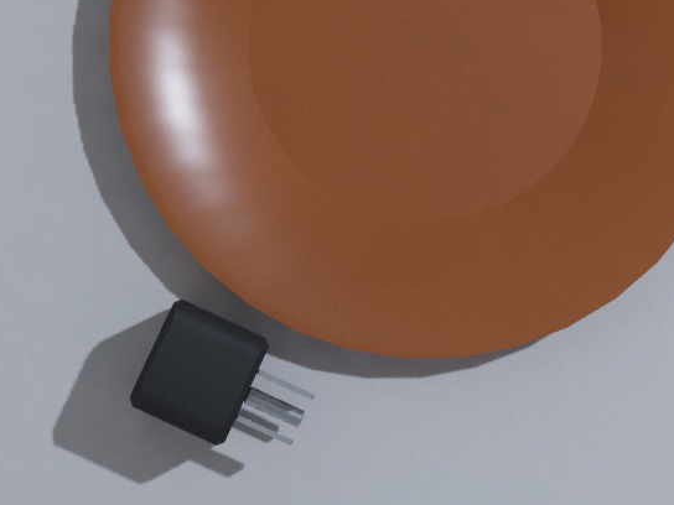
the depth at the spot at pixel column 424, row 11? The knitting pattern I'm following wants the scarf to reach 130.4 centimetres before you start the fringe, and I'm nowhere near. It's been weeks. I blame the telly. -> It's roughly 90.9 centimetres from the lens.
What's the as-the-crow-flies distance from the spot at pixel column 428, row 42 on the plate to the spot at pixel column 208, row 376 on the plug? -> About 10.9 centimetres, straight-line.
